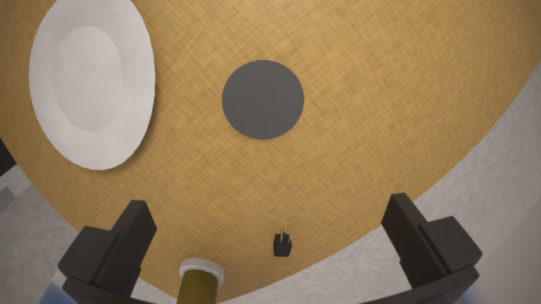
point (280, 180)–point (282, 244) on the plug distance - 107 mm
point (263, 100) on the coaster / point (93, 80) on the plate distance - 228 mm
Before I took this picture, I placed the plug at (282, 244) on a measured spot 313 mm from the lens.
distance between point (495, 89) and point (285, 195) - 439 mm
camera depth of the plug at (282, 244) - 313 mm
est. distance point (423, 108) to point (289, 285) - 1701 mm
